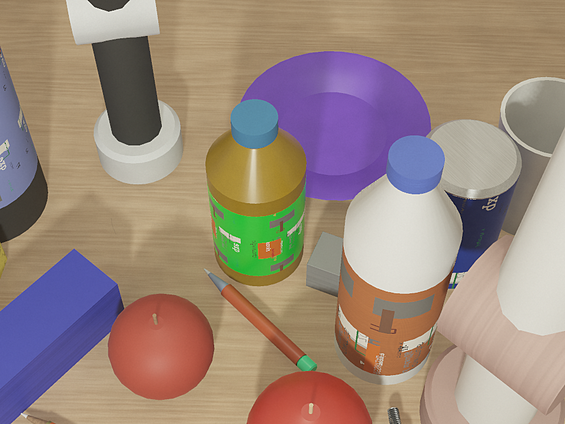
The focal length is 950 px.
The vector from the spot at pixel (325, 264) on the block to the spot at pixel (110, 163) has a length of 19 cm.
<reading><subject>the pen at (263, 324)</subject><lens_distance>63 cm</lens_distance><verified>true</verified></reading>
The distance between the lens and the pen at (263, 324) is 63 cm.
